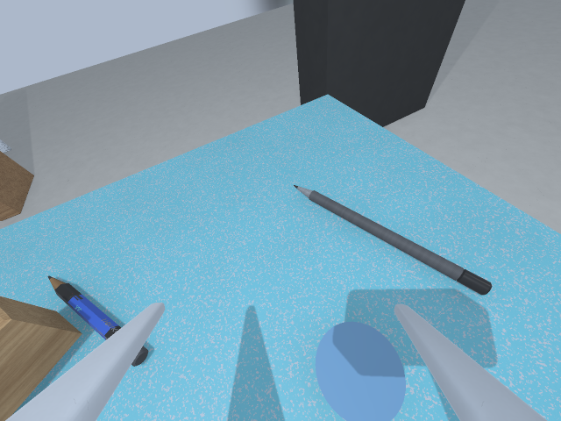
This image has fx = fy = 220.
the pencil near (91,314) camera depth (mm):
137
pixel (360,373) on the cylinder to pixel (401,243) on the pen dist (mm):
78
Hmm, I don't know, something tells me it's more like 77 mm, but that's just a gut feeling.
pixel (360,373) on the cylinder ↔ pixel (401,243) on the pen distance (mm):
78
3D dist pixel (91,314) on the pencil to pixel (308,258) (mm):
140
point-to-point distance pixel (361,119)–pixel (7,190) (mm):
2056
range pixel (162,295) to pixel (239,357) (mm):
67
